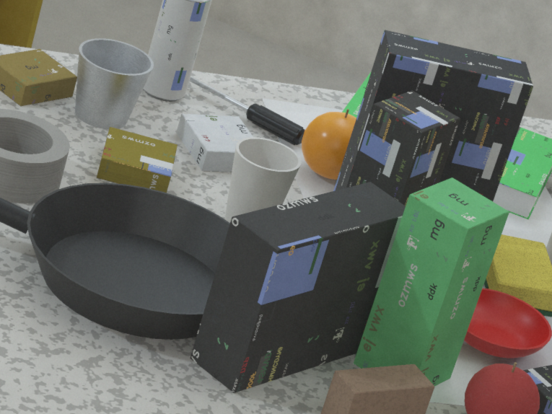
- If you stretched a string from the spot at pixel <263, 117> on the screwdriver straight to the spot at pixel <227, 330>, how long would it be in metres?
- About 0.55 metres.
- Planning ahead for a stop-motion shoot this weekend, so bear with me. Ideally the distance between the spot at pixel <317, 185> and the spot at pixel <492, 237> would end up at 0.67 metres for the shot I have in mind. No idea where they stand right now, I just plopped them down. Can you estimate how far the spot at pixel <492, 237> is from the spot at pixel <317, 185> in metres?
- Straight line: 0.42 metres.
